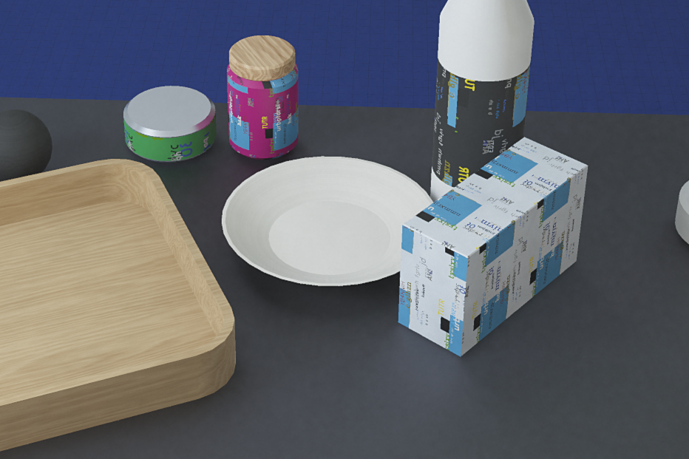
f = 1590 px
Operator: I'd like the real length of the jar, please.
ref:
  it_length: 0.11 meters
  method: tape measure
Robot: 0.11 meters
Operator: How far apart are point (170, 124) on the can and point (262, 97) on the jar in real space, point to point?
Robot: 0.09 meters
